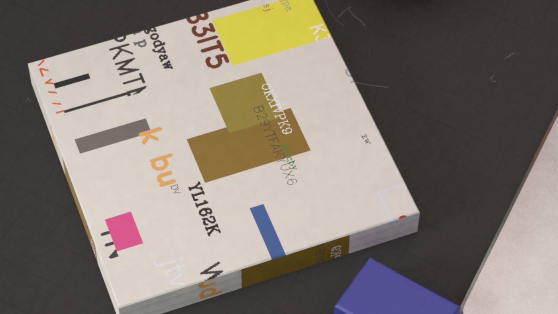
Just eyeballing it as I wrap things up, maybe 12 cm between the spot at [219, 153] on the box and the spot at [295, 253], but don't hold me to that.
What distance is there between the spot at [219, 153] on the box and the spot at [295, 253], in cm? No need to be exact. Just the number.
7
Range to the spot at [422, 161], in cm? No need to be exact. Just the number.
95
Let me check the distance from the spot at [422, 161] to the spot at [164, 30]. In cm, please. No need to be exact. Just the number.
16
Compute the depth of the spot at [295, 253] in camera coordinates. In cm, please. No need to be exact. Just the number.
90
